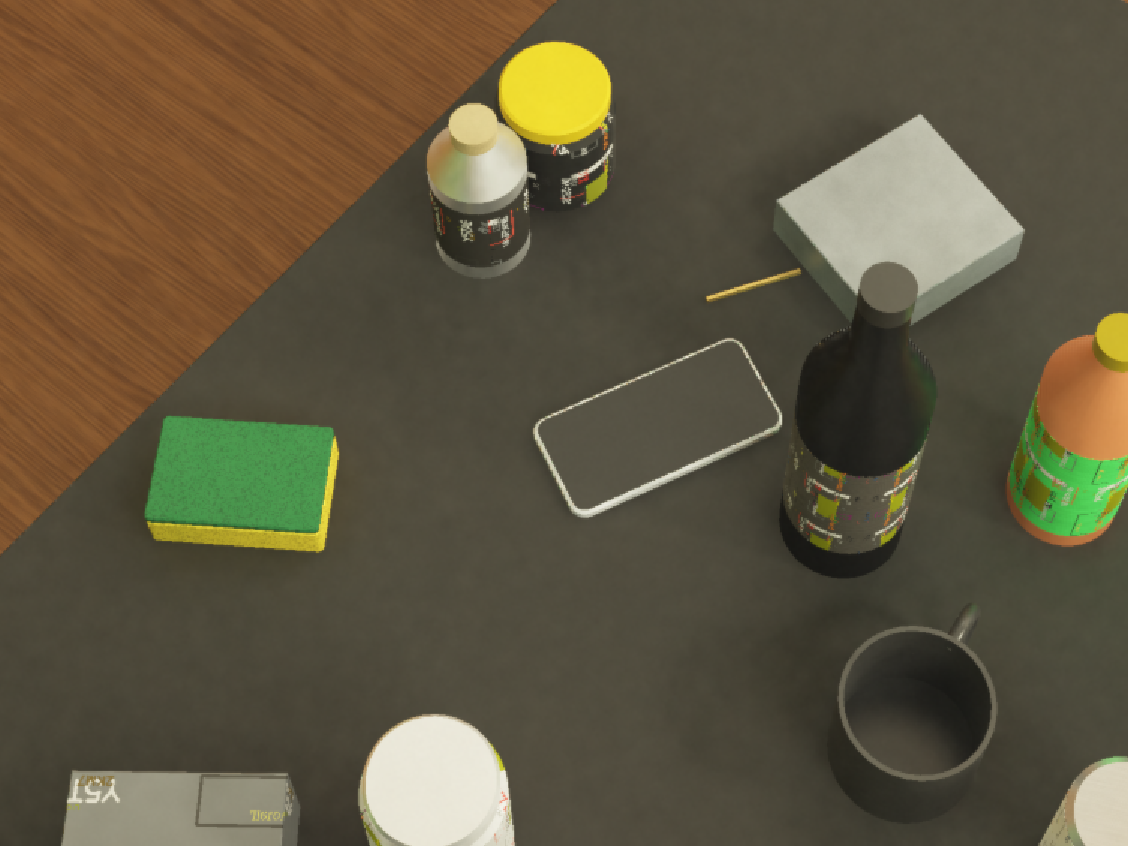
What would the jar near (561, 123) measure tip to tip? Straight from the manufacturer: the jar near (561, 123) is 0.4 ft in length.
0.4 ft

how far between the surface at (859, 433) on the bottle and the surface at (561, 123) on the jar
1.2 ft

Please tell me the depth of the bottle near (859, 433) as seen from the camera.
4.5 ft

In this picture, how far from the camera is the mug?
4.9 ft

